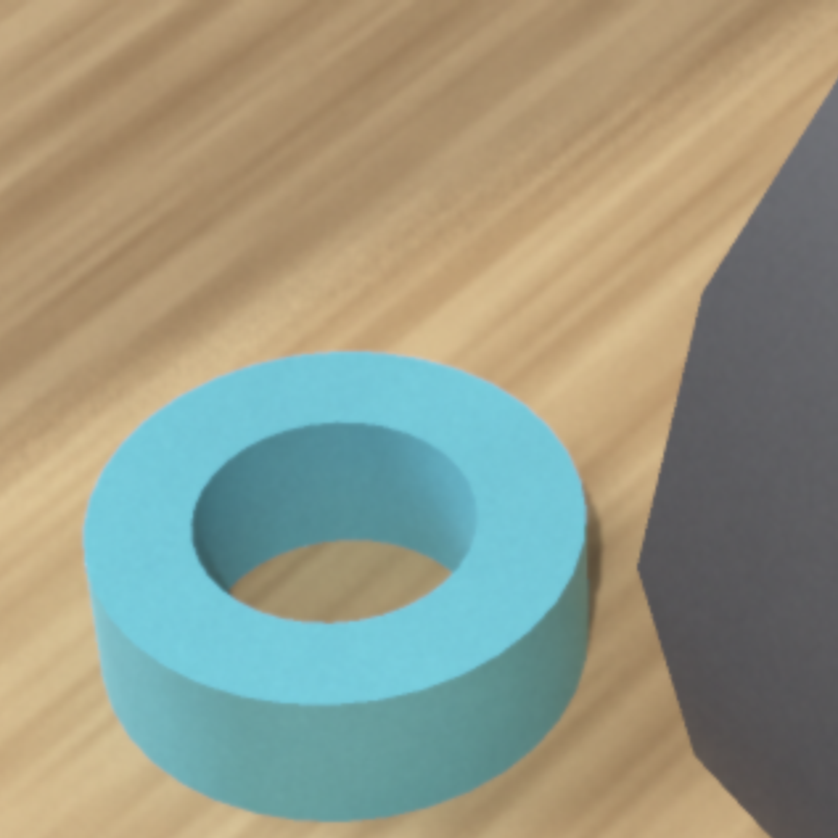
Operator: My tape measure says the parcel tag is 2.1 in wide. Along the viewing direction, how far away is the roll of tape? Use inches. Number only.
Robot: 16.5
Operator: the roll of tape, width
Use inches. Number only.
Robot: 2.1
